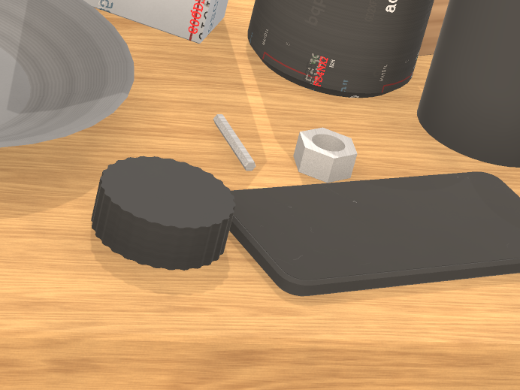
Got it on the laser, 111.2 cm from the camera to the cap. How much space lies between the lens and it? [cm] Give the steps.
Distance from the camera = 111.2 cm (from the question)
Answer: 111.2 cm
